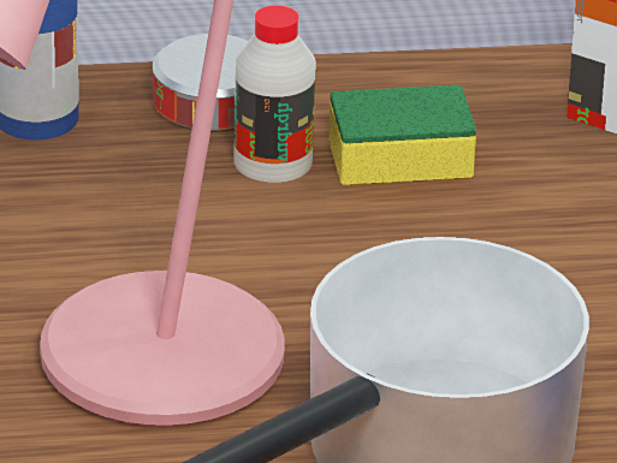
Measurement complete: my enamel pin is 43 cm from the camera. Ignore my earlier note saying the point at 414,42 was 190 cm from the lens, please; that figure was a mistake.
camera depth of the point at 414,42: 299 cm
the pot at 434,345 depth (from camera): 233 cm
